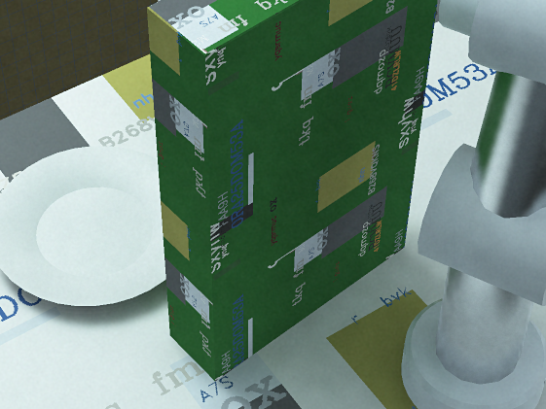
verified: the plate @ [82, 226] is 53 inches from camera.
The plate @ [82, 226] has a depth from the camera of 53 inches.
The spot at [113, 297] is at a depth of 50.2 inches.
